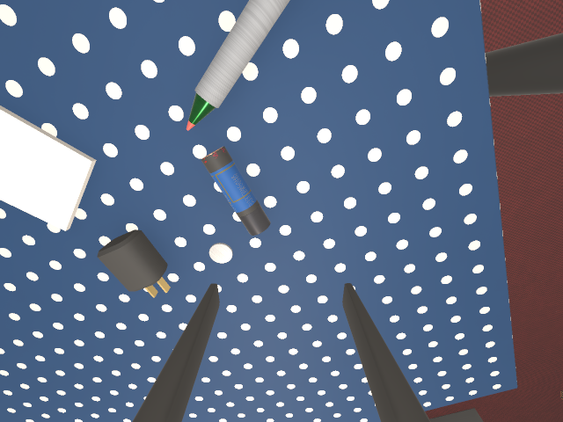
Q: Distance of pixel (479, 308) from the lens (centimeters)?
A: 23
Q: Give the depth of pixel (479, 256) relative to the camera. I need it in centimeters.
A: 20.5
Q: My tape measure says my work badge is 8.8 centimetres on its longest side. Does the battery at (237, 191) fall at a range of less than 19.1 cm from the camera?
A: Yep.
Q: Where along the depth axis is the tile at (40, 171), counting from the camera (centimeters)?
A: 16.6
